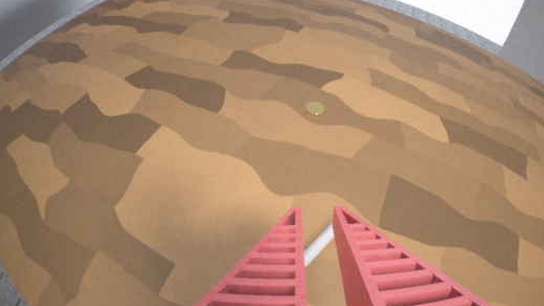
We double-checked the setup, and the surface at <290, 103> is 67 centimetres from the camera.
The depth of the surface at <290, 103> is 67 centimetres.
